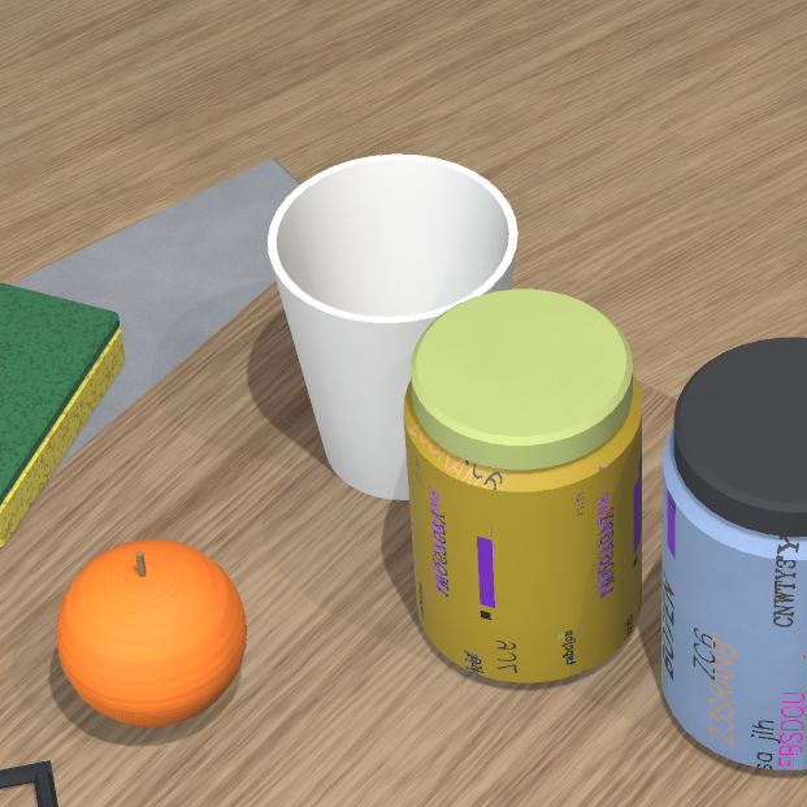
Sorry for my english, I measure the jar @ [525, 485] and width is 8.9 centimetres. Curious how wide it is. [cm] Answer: 8.9 centimetres
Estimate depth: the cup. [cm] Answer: 141.8 centimetres
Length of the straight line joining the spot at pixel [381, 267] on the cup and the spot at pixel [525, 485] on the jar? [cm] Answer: 19.6 centimetres
